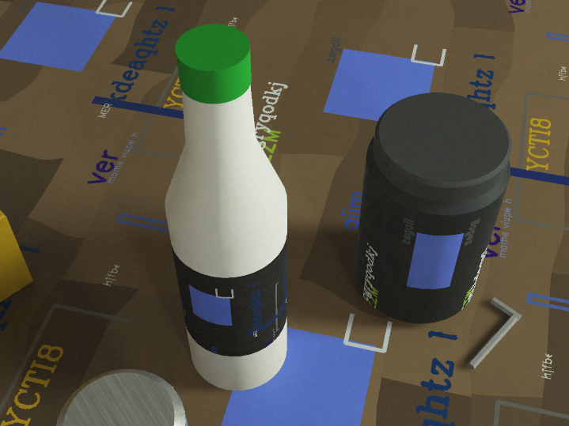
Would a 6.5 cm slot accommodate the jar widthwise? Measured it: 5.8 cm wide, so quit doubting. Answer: Yes.
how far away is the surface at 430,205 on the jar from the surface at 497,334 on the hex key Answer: 9.5 cm.
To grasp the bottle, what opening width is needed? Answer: 4.5 cm.
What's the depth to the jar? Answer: 32.5 cm.
